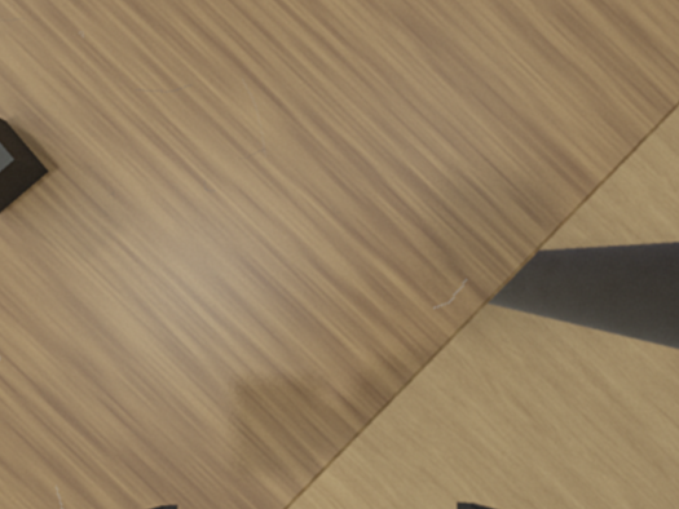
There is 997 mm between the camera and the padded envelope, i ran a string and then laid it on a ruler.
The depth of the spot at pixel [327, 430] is 234 mm.
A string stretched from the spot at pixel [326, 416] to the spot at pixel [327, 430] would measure 6 mm.
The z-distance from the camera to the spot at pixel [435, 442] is 1006 mm.
